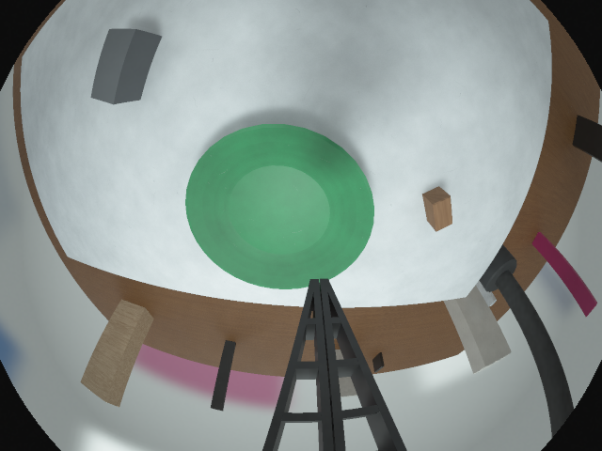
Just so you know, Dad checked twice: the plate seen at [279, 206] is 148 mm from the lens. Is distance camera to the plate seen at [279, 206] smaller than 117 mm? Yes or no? no
